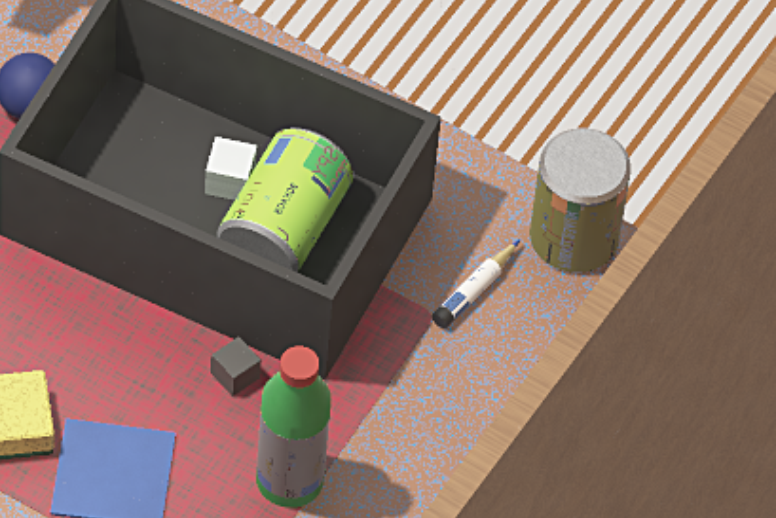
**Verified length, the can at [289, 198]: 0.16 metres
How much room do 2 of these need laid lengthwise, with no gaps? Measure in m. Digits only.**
0.32

